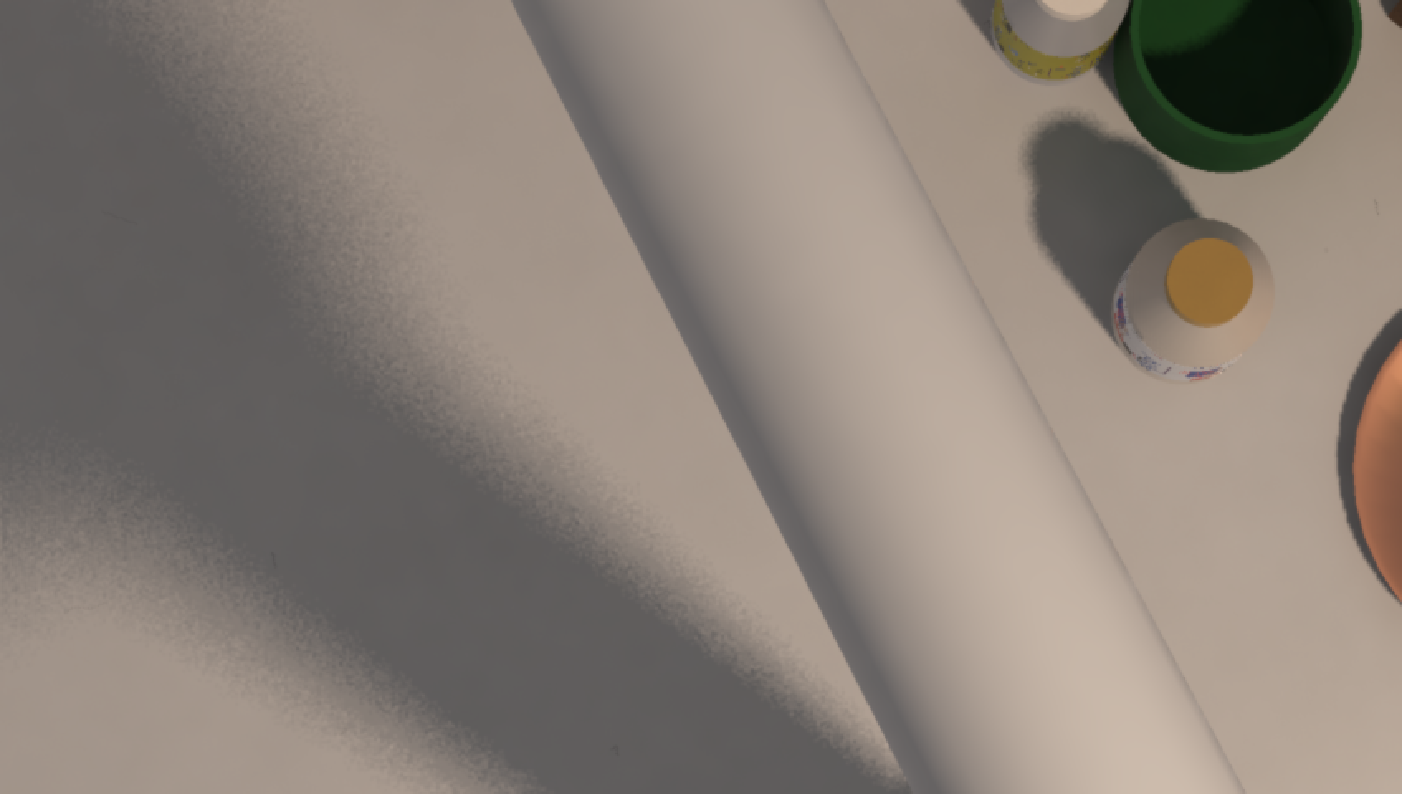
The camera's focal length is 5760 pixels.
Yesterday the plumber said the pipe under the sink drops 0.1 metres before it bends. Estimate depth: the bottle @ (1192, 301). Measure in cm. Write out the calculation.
True size ≈ 5.1 cm
Endpoints: (1140, 250), (1242, 352)
Apparent size = √((1242 - 1140)² + (352 - 250)²) = 144 px
Depth = focal length × true size / apparent size = 5760 × 5.1 / 144 = 204.0 cm
